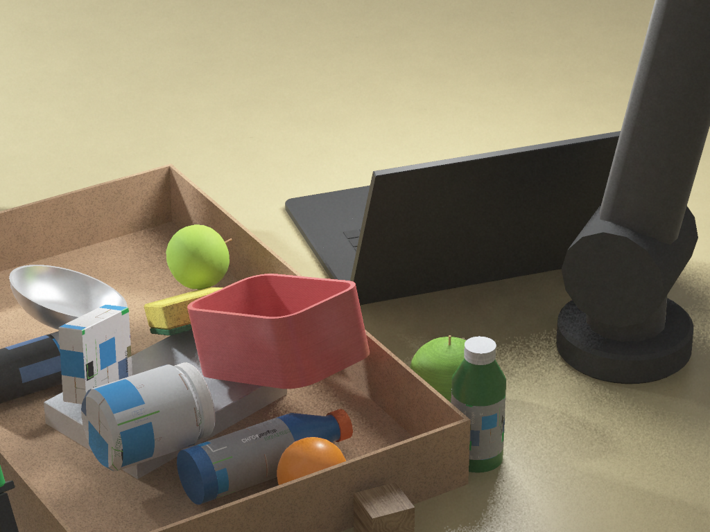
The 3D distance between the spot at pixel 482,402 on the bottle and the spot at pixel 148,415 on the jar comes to 0.32 m.
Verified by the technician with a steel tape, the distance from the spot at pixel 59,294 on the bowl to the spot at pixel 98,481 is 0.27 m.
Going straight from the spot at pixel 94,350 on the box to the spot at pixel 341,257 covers 0.41 m.
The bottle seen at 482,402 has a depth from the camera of 2.24 m.
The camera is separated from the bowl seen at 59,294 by 2.45 m.
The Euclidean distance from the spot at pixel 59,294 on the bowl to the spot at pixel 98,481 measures 0.27 m.
